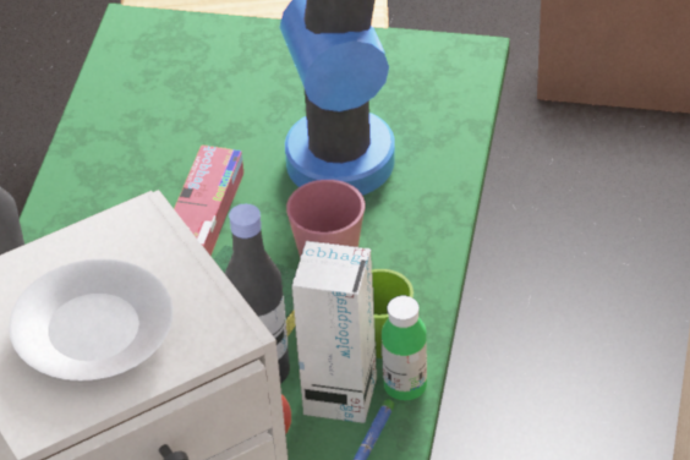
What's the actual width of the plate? 14 centimeters
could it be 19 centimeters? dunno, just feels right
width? 14 centimeters
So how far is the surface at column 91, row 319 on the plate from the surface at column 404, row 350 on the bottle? 39 centimeters
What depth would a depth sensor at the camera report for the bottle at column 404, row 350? 199 centimeters
